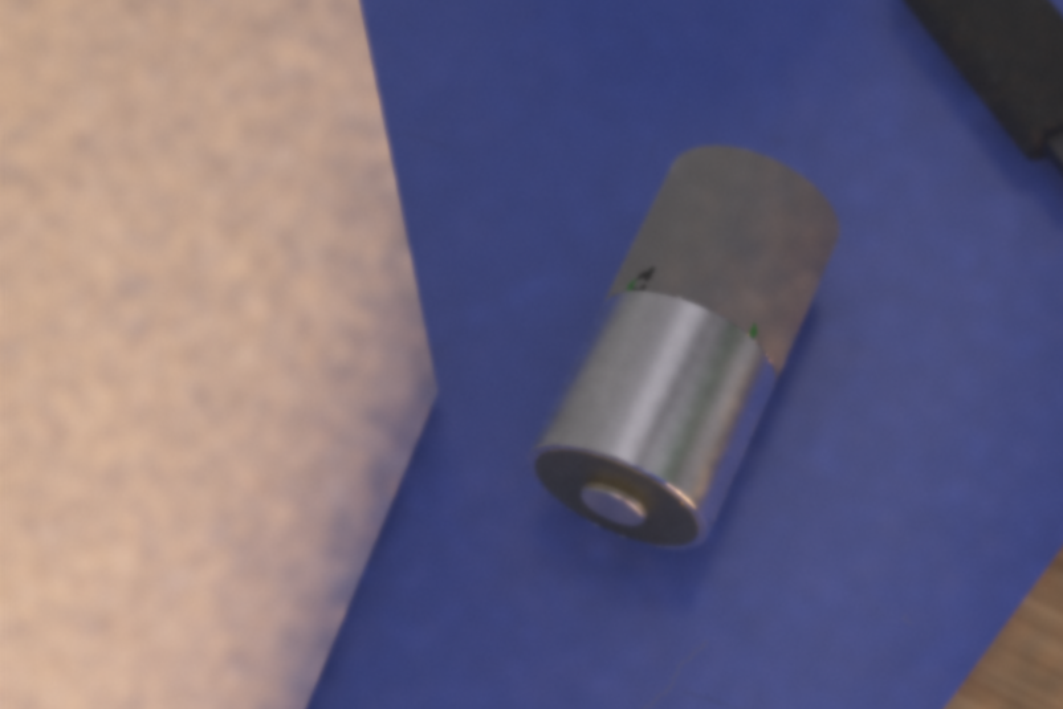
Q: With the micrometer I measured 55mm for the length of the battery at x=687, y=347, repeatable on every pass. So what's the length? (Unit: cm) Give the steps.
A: Actual size = 5.5 cm (as stated)
There's nothing to calculate: the length is 5.5 cm.
